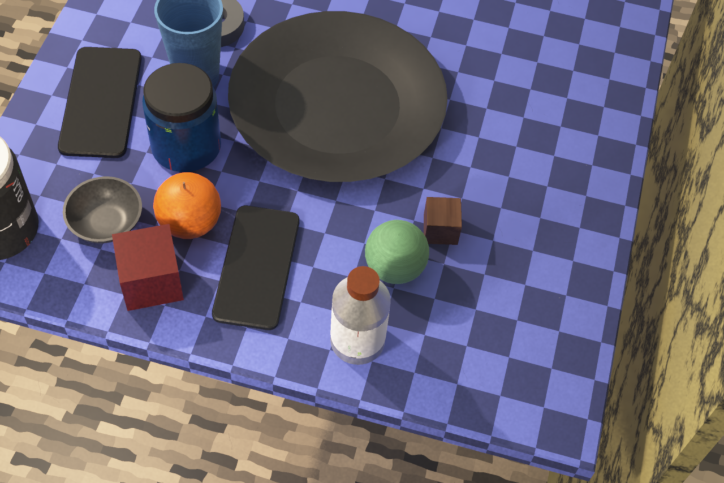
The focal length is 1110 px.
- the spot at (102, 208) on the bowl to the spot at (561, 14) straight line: 24.2 in.
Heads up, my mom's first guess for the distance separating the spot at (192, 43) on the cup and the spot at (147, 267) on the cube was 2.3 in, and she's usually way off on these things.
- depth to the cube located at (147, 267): 43.1 in.
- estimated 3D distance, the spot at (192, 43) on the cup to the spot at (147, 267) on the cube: 10.4 in.
